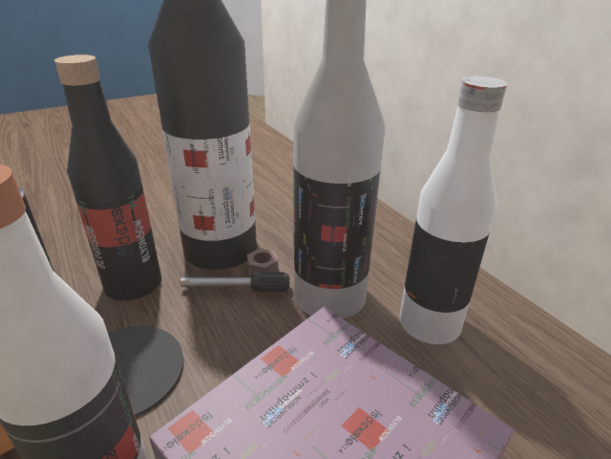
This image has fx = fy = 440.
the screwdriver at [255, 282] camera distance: 456 mm
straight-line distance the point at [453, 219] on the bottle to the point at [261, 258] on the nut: 238 mm
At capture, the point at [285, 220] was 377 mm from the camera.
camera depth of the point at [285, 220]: 377 mm
